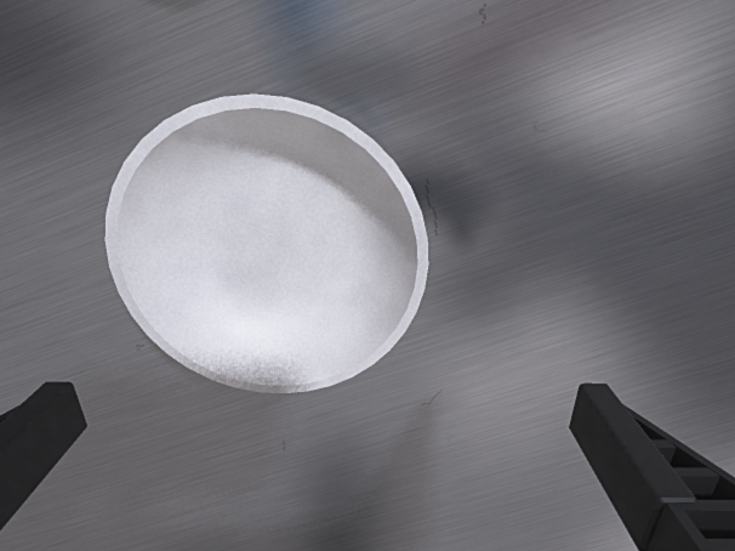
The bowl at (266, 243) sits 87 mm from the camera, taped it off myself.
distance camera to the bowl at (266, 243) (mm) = 87
